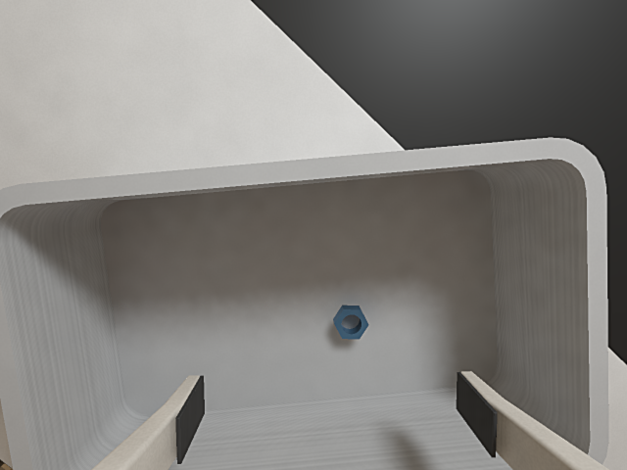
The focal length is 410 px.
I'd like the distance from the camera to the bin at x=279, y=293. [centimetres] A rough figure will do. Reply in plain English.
The depth is 22 cm.
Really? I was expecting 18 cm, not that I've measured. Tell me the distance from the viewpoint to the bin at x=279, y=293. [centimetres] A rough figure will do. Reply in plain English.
22 cm.
